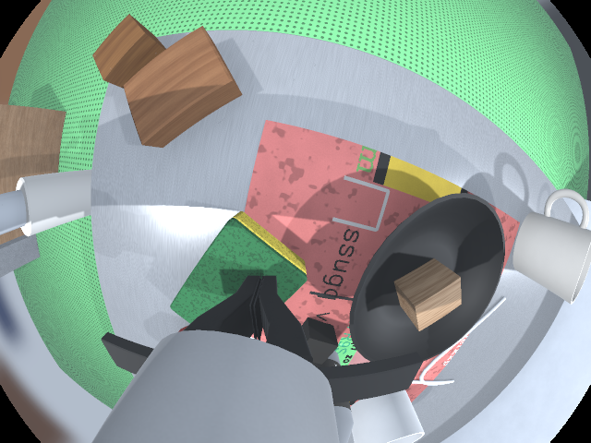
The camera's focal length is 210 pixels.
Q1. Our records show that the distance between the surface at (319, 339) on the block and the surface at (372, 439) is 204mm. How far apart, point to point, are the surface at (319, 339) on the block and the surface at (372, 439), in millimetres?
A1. 204mm

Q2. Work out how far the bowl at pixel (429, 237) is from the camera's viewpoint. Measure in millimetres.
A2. approx. 163mm

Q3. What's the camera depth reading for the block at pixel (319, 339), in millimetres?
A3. approx. 159mm

